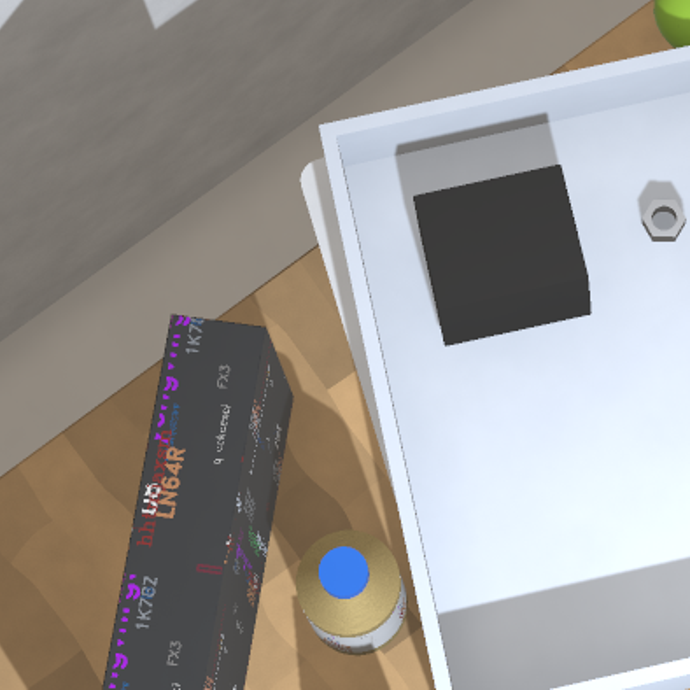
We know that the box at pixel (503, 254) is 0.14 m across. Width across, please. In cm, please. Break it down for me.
Physical size = 14.0 cm, as given
No estimate is needed, so the answer is 14.0 cm.
